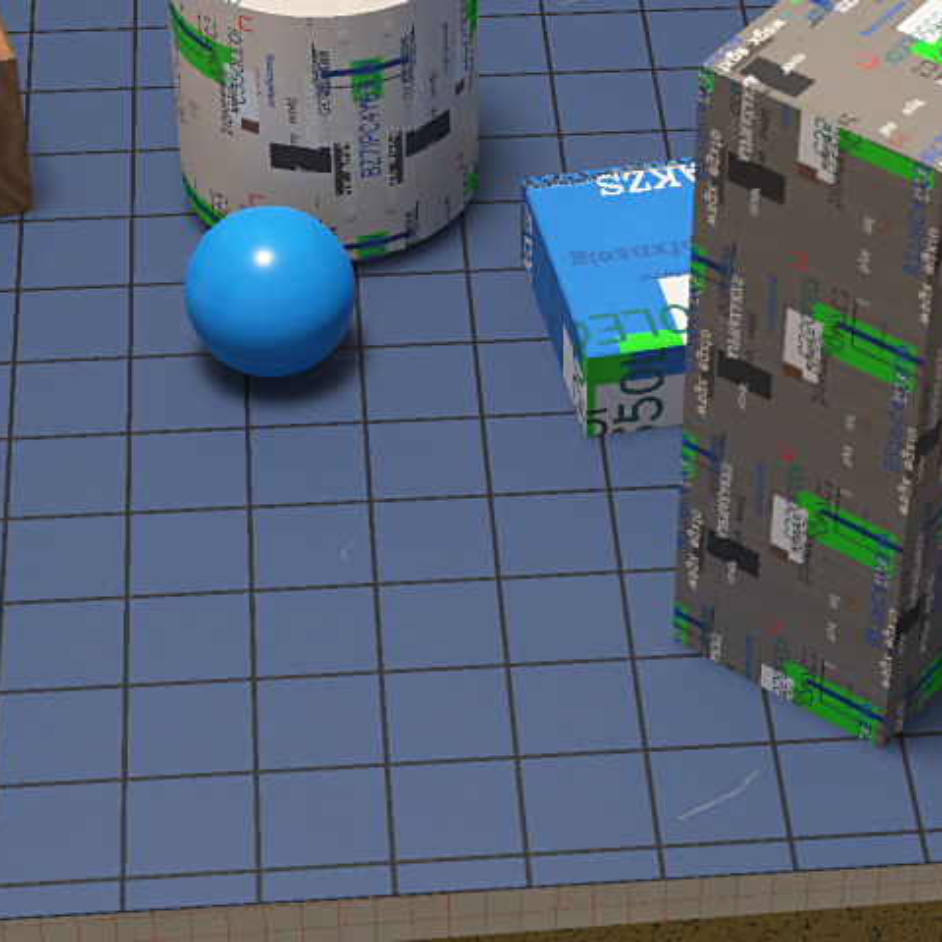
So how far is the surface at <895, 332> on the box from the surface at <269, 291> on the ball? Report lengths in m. 0.2 m
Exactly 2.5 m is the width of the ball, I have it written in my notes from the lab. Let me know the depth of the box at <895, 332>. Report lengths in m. 0.695 m
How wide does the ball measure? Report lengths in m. 2.5 m can't be right. It looks like about 0.041 m.
